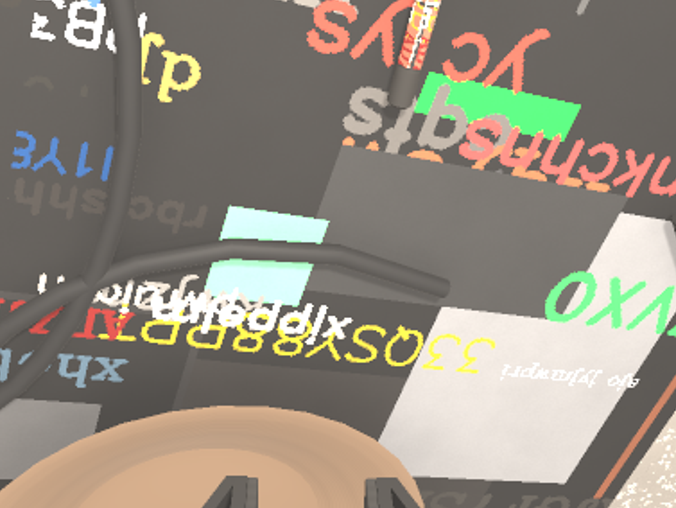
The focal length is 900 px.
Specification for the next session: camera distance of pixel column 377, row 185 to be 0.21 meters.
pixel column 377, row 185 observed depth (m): 0.26
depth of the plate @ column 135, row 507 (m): 0.31
